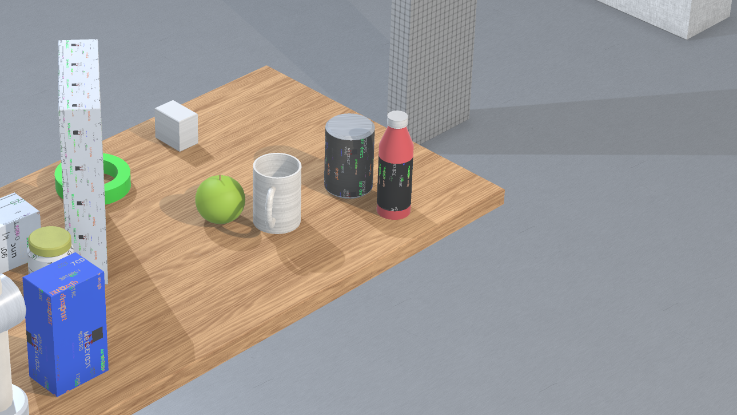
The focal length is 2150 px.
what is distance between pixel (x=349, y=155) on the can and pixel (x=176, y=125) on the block 0.3 meters
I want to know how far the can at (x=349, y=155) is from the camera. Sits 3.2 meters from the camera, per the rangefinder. 3.2 meters
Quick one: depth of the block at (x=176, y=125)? 3.32 meters
